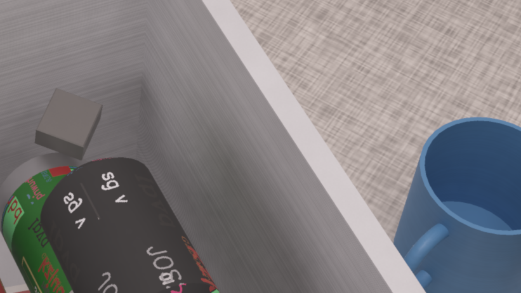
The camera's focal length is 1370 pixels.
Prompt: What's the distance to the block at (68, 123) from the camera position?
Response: 788 mm

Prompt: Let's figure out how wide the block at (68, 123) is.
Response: 31 mm

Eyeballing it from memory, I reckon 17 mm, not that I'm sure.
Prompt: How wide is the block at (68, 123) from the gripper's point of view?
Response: 31 mm

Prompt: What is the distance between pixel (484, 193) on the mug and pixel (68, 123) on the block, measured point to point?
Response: 294 mm

